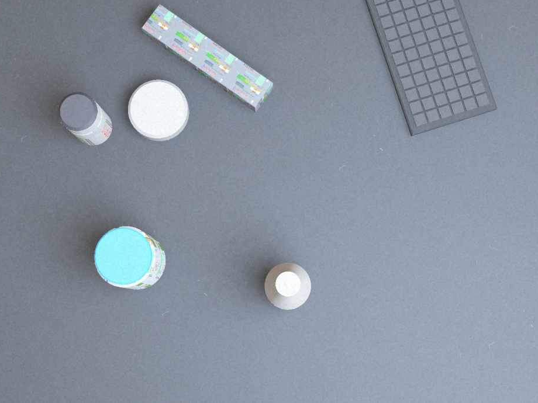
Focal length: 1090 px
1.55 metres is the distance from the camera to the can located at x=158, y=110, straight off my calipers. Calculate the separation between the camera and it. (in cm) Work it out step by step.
Depth ≈ 155.0 cm (from the question)
No estimate is needed, so the answer is 155.0 cm.
